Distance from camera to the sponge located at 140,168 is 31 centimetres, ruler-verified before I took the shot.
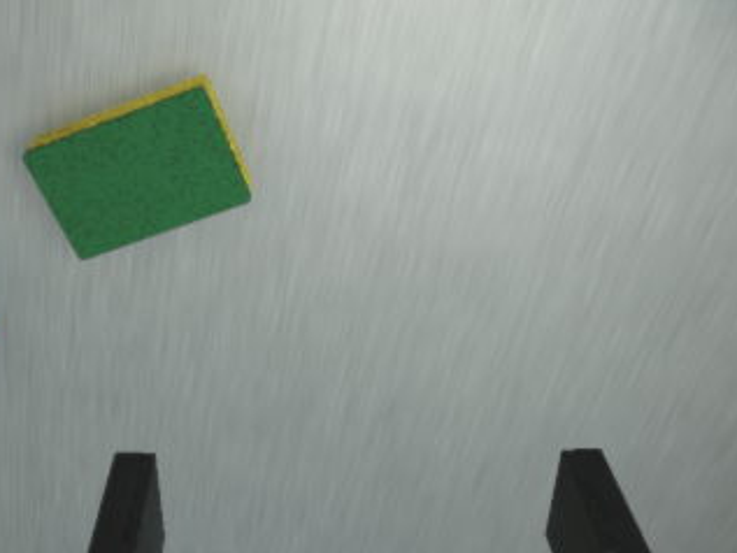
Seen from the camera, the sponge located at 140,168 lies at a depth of 31 centimetres.
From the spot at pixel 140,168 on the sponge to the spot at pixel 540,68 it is 15.2 centimetres.
